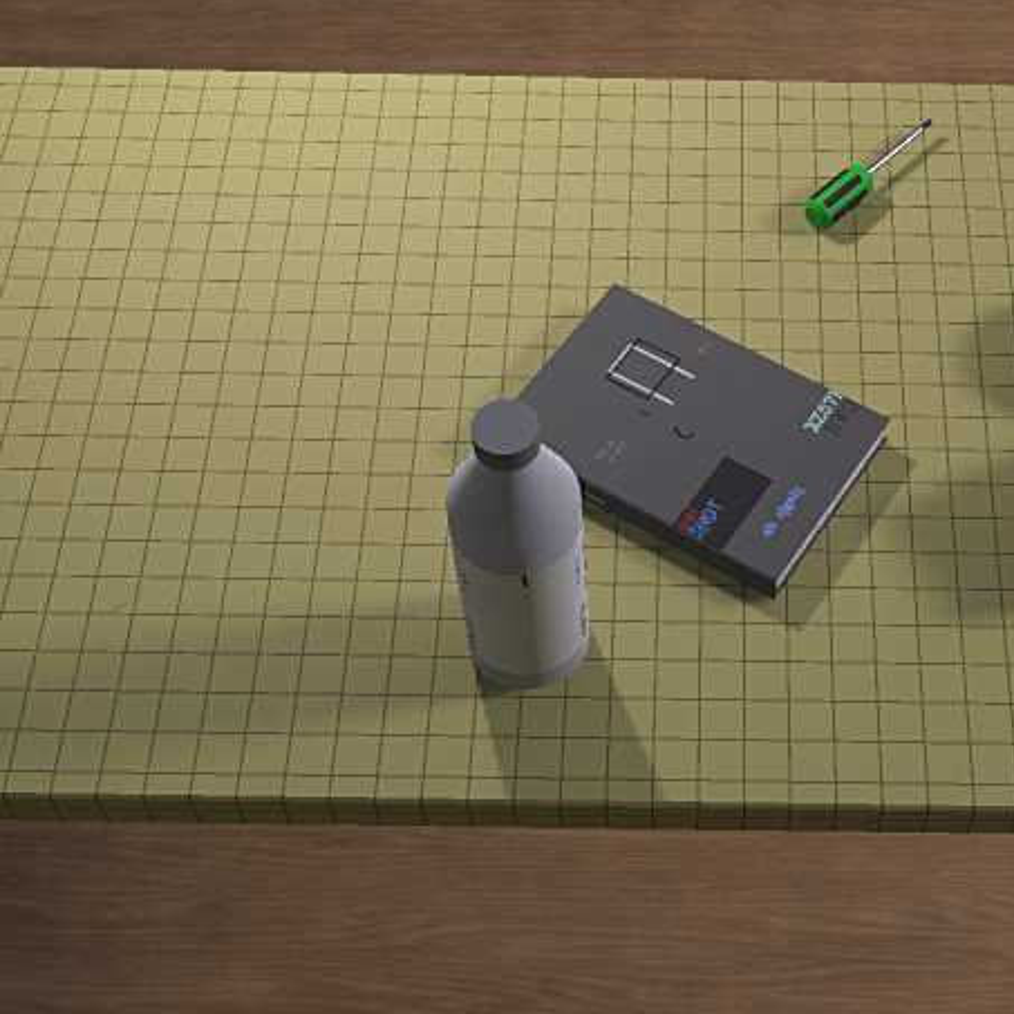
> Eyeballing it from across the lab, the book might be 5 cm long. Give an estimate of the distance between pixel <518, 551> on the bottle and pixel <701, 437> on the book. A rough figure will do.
about 20 cm
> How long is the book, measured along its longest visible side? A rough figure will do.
about 18 cm
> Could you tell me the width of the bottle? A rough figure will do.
about 6 cm
